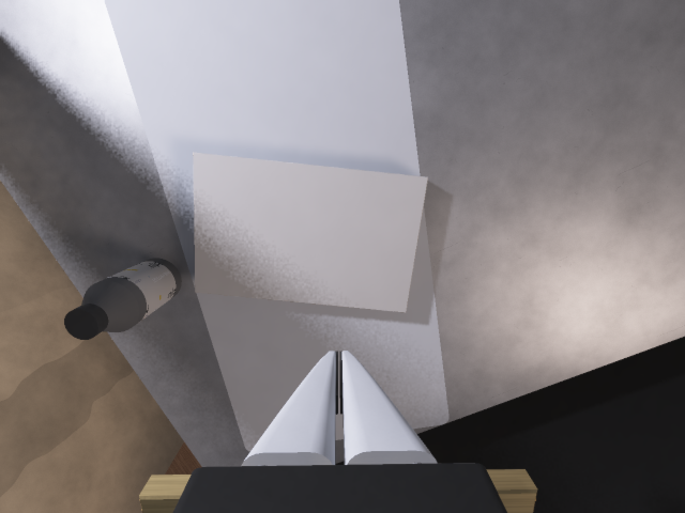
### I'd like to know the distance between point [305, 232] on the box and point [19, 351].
522 mm.

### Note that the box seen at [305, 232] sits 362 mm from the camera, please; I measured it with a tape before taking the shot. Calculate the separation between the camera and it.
362 mm.

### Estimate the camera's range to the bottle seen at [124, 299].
317 mm.

